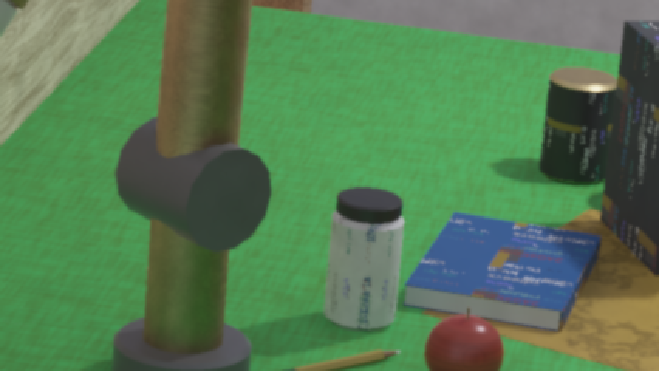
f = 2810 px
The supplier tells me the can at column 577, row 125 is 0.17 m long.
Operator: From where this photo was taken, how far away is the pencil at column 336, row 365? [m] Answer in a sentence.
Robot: The depth is 3.32 m.
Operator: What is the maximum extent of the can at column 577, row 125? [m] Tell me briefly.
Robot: 0.17 m.
